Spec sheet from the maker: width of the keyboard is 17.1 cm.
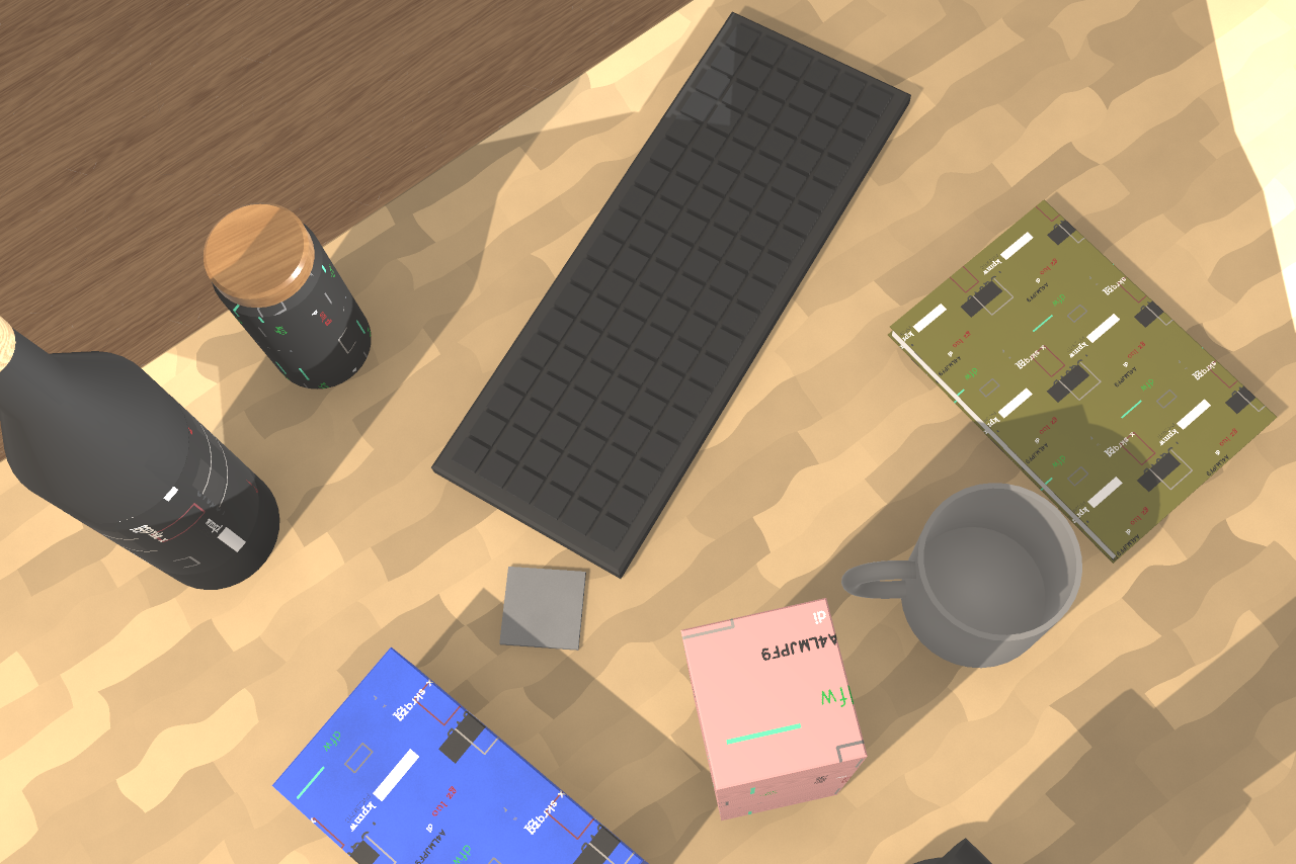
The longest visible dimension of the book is 24.4 cm.
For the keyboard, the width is 17.1 cm.
